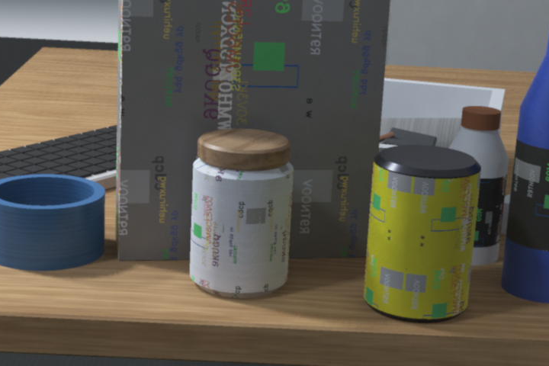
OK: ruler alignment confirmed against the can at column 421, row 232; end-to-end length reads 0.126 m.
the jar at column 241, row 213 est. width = 0.07 m.
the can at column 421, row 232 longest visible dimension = 0.126 m.
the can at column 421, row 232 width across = 0.073 m.
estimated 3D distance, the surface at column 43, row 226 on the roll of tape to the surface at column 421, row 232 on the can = 0.278 m.
